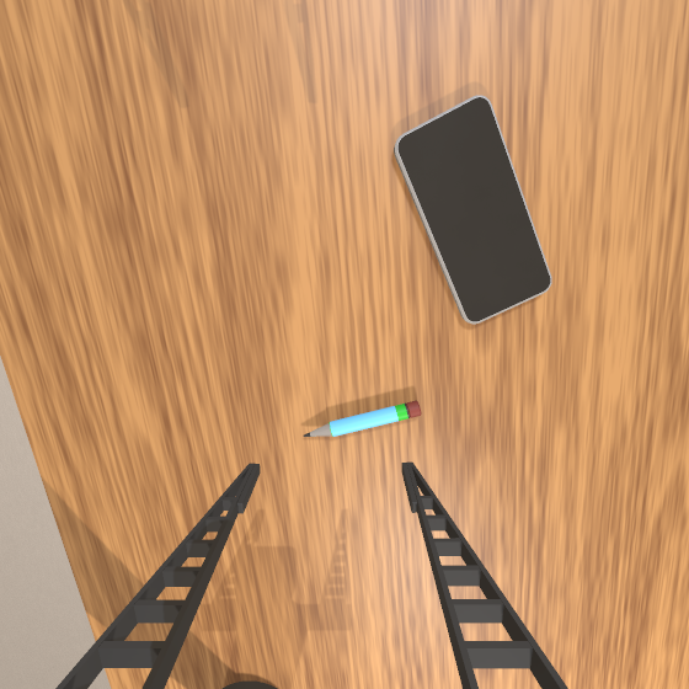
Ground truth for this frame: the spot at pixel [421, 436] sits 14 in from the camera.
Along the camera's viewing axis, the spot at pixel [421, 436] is 14 in out.
